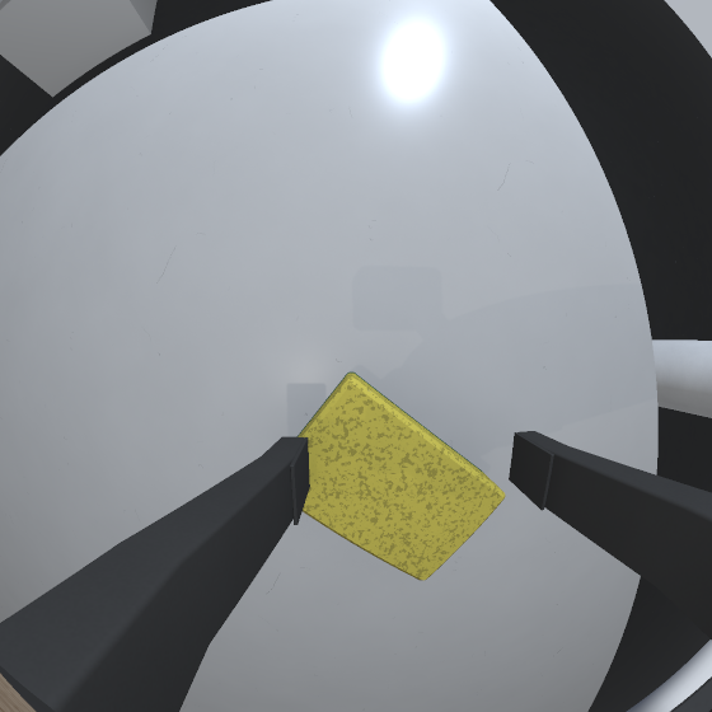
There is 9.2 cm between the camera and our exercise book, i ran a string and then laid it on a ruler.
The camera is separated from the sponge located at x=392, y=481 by 12.7 cm.
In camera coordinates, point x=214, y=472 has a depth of 15.8 cm.
